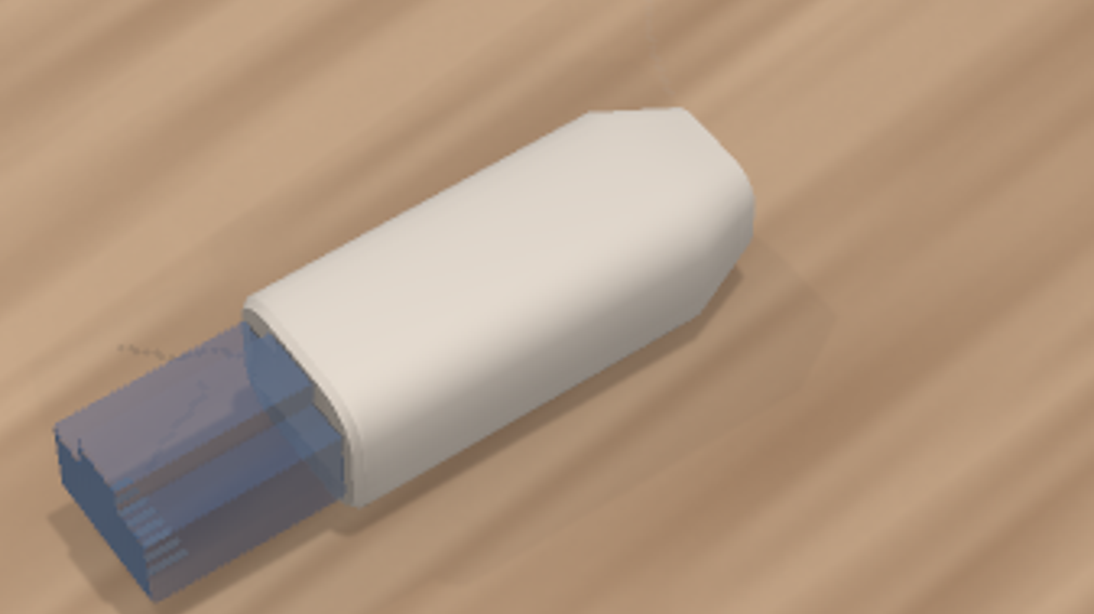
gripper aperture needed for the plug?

1.5 cm

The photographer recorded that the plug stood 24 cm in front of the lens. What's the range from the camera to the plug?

24 cm

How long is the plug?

4.6 cm

